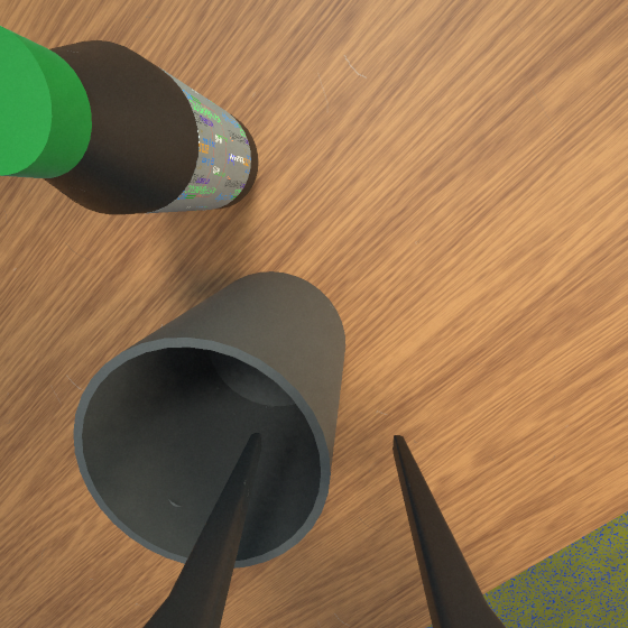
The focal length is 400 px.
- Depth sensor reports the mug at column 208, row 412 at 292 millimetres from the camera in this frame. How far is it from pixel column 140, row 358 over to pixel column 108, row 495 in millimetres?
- about 66 millimetres
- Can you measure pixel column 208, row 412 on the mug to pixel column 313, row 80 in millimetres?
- about 241 millimetres
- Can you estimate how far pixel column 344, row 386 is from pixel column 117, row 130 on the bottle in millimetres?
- about 242 millimetres
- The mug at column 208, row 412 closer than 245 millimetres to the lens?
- no
